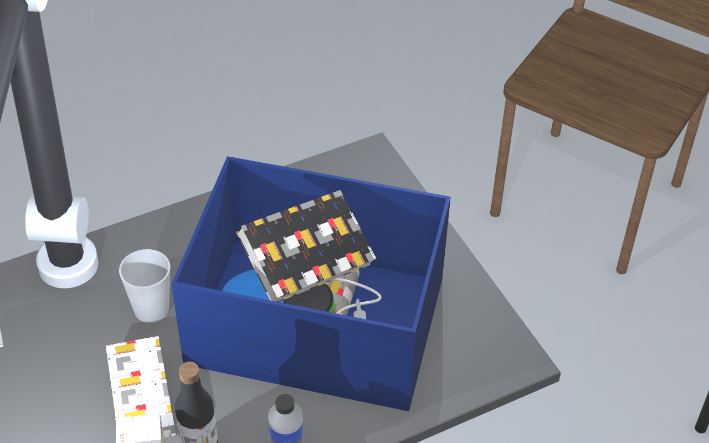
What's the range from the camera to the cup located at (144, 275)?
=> 7.4 ft.
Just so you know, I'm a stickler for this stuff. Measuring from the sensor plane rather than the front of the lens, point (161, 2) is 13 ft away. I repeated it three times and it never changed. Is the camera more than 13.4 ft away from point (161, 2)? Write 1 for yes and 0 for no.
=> 0
